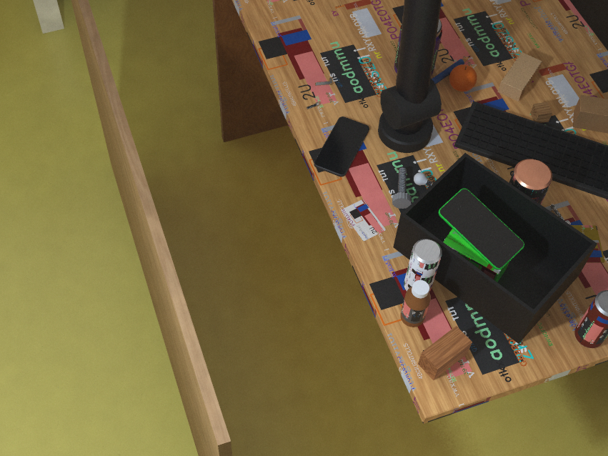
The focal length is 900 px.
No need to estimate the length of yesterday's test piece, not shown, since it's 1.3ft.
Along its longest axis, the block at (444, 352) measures 0.3ft.
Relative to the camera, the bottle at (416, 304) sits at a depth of 5.3ft.
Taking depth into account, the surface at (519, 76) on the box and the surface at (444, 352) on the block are 2.3ft apart.
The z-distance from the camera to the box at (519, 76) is 6.5ft.
